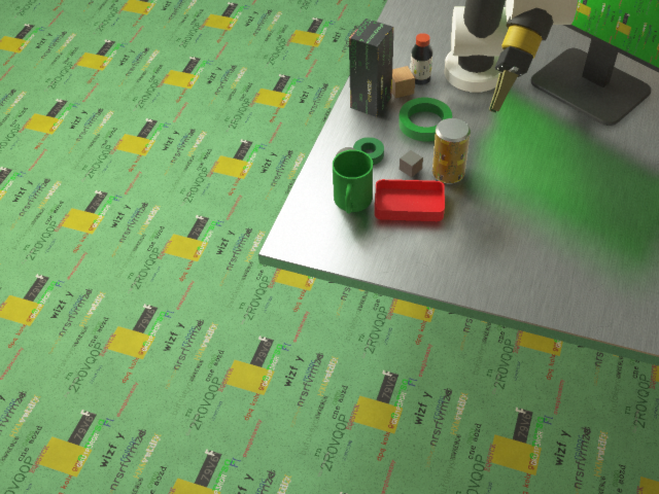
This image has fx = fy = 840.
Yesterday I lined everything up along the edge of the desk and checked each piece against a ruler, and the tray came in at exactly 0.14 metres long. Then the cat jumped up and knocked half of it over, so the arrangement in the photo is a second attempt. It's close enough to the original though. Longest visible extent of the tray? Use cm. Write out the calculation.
True size ≈ 14.0 cm (as stated)
There's nothing to calculate: the length is 14.0 cm.
